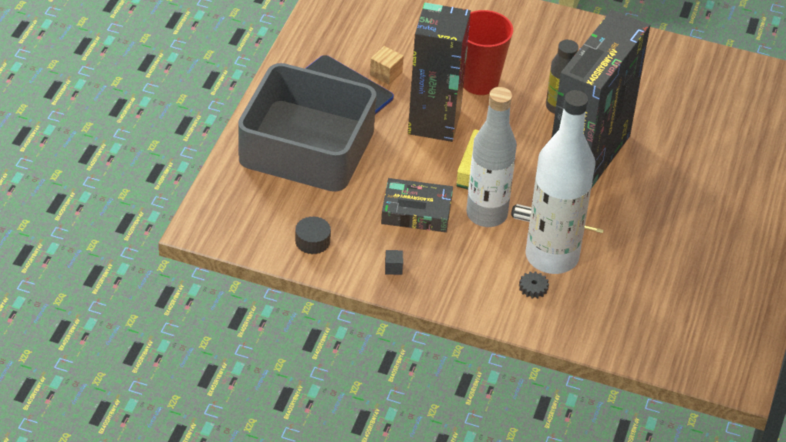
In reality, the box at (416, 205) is 0.09 meters wide.
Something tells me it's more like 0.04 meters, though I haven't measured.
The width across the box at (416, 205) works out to 0.09 meters.
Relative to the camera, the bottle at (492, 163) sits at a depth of 2.76 meters.
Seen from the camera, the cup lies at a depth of 2.97 meters.
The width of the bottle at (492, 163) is 0.06 meters.
